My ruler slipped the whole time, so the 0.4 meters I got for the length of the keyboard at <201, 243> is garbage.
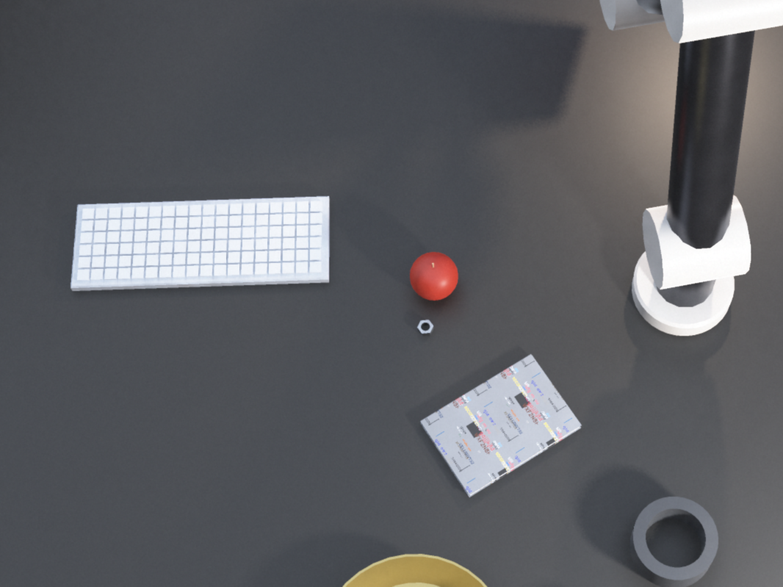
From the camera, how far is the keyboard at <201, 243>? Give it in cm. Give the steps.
True size ≈ 35.6 cm
Edge pixels: (74, 247), (328, 239)
Size in the image = √((328 − 74)² + (247 − 239)²) = 254 px
Focal length ≈ 1500 px
Depth = focal length × true size ÷ size in the image = 1500 × 35.6 ÷ 254 = 210.2 cm
